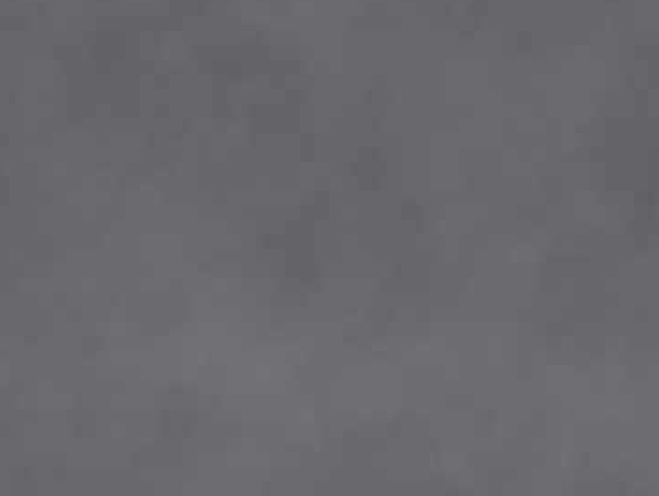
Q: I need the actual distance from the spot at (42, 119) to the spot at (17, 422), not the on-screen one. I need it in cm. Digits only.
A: 7.8
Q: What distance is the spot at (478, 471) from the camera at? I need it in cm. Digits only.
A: 65.3
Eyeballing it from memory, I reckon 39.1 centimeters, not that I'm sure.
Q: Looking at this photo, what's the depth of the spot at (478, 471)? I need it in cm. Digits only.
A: 65.3
